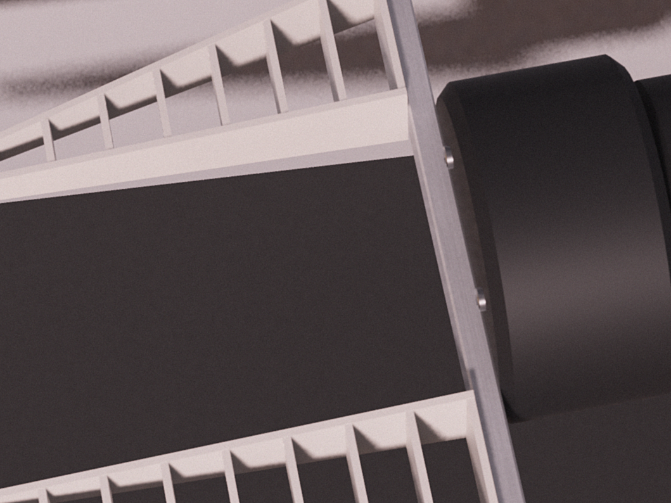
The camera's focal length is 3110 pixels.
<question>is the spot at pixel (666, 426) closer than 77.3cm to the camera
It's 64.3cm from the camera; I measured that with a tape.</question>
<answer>yes</answer>
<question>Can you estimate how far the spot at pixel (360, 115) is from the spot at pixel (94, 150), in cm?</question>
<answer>14.4cm</answer>
